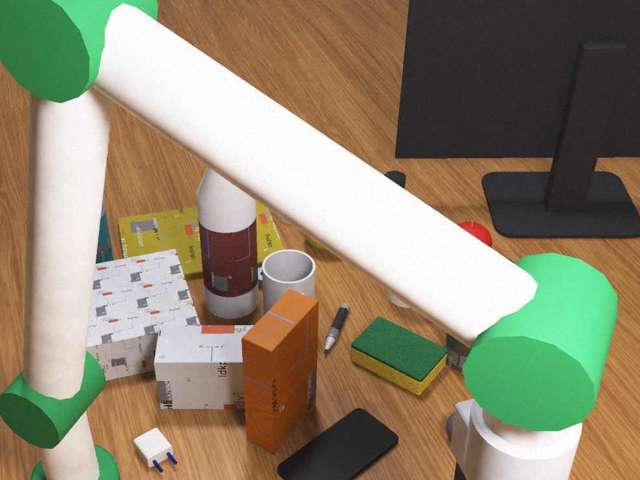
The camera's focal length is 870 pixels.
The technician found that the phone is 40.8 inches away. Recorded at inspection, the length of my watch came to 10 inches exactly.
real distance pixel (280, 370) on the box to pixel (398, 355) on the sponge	8.8 inches
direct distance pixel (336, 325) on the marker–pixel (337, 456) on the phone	8.7 inches
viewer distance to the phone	40.8 inches
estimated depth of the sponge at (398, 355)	44.4 inches
